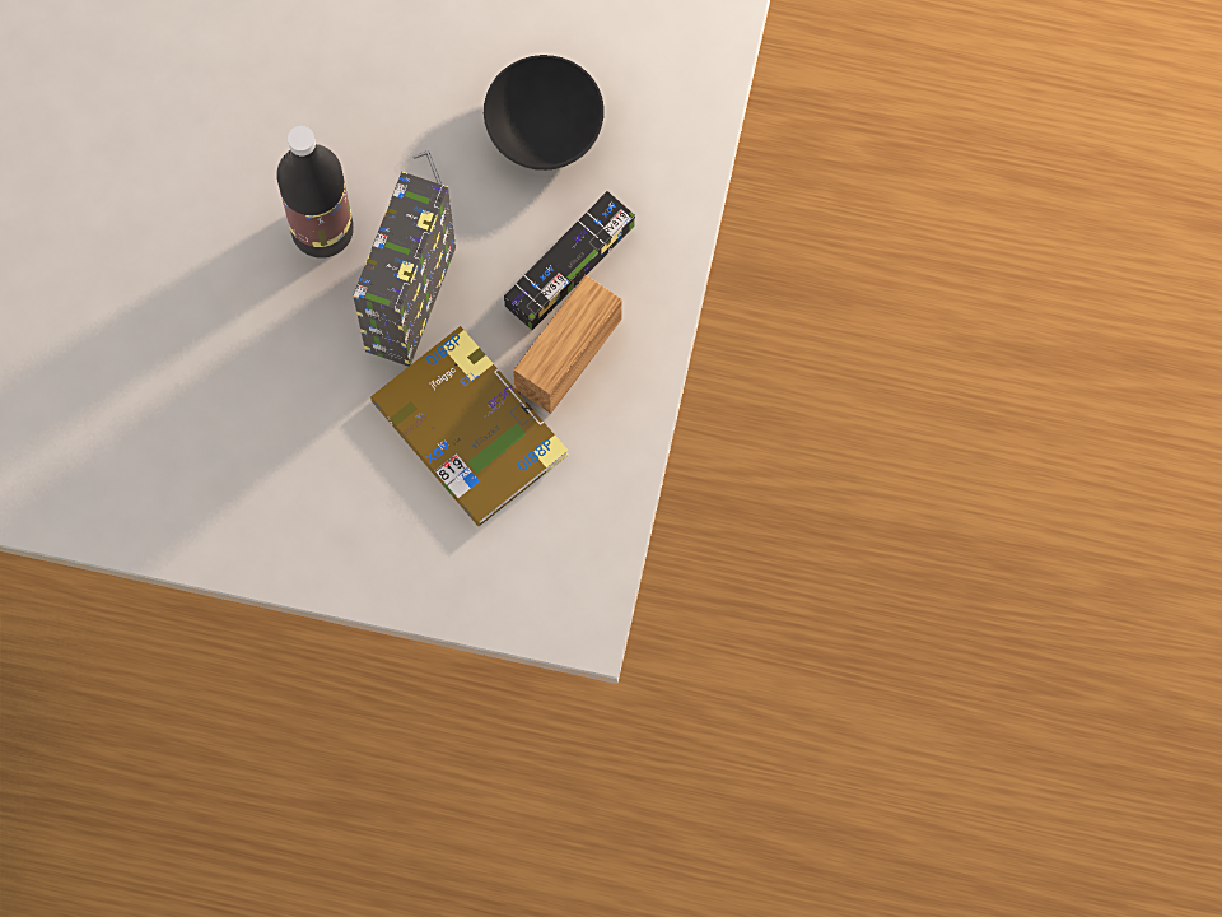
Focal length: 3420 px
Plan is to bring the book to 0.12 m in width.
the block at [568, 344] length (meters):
0.16
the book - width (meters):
0.14
